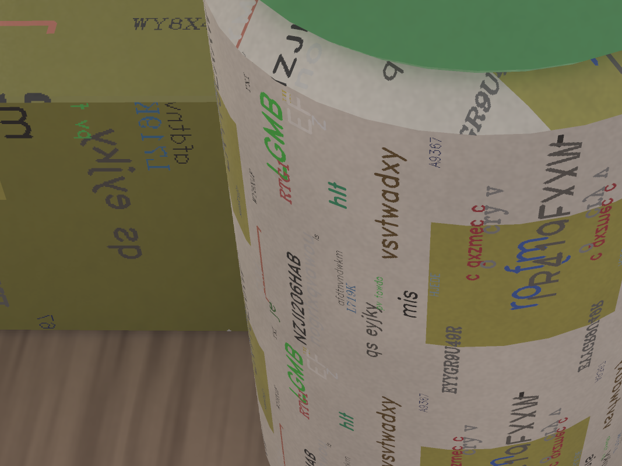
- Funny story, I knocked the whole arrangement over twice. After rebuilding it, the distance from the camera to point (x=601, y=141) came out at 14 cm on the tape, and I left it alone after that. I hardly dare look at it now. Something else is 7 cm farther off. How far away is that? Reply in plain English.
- That comes to 21 cm.
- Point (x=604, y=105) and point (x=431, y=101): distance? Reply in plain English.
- The direct distance between point (x=604, y=105) and point (x=431, y=101) works out to 2 cm.
